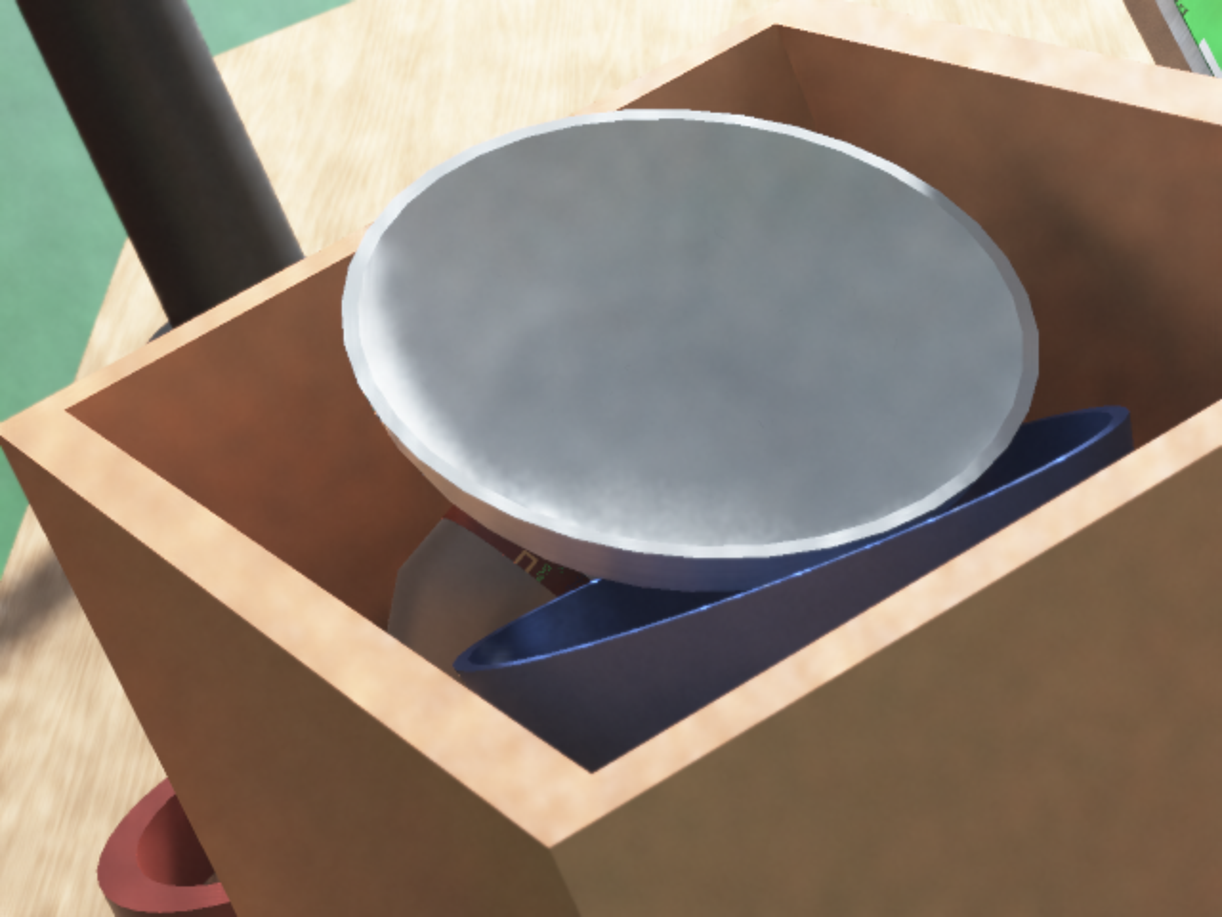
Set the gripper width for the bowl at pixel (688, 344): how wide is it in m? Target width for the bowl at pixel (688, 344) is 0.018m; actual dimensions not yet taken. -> The width across the bowl at pixel (688, 344) works out to 0.127m.
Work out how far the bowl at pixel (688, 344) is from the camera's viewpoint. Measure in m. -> The distance from the camera to the bowl at pixel (688, 344) is 0.768m.
